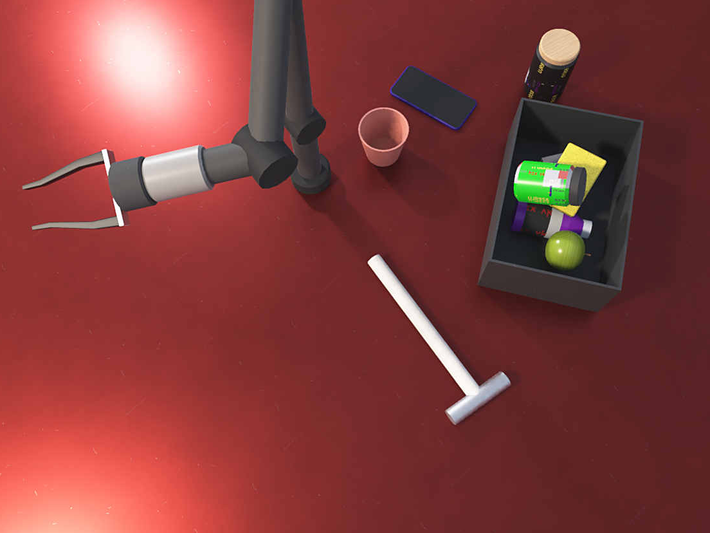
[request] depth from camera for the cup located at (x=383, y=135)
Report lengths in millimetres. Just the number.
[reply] 1272
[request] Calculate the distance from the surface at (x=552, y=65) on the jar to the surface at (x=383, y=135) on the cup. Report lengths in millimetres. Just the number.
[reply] 314
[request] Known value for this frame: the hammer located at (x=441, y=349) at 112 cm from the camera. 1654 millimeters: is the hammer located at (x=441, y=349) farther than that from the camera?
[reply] no
